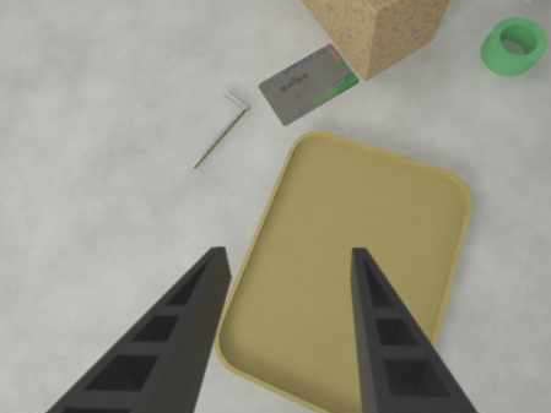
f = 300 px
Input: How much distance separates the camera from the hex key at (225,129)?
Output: 11.3 inches
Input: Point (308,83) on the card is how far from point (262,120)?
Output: 2.3 inches
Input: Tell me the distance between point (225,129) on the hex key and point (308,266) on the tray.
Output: 5.8 inches
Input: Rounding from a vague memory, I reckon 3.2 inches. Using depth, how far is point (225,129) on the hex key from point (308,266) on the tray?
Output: 5.8 inches
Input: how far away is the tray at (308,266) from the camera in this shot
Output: 9.9 inches
